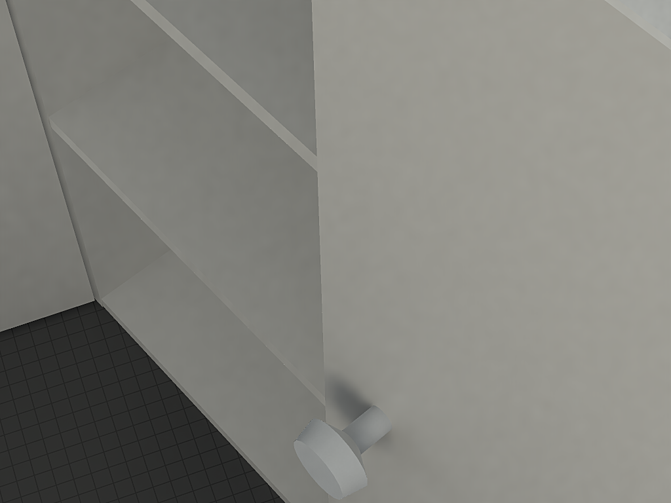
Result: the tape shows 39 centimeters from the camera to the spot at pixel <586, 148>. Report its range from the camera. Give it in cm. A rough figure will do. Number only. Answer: 39
